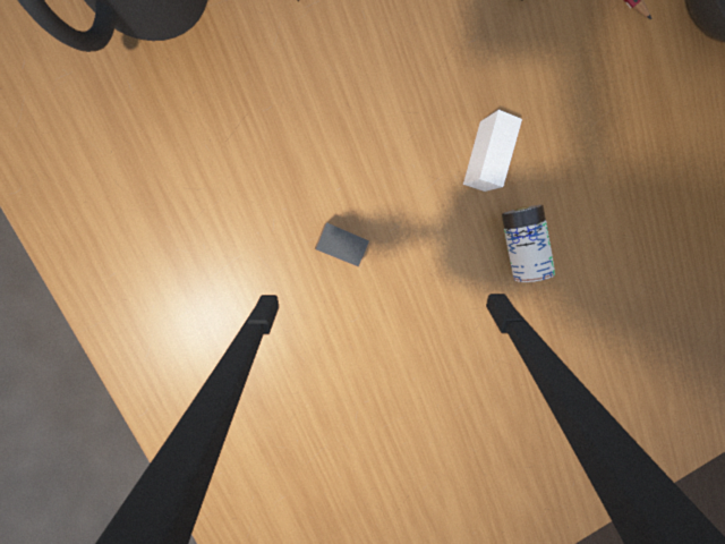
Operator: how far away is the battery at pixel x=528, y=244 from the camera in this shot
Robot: I'd estimate 26.6 centimetres.
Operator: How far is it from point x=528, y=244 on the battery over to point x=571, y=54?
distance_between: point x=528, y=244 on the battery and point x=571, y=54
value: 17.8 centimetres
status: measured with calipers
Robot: Using the given value, 17.8 centimetres.
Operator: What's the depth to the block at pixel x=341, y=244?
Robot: Depth: 24.1 centimetres.
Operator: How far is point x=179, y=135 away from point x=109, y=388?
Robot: It comes to 19.4 centimetres.
